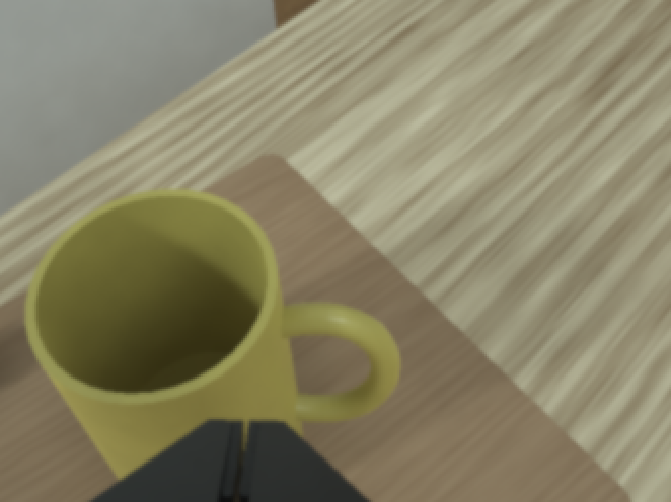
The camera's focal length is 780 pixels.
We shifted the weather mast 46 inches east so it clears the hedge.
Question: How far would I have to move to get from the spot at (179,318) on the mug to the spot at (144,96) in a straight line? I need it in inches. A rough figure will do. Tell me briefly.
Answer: Around 25 inches, point to point.

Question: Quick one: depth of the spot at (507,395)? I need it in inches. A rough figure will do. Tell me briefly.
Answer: Somewhere near 13 inches.

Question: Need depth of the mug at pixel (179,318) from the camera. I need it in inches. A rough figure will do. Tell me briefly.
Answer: It's about 12 inches away.

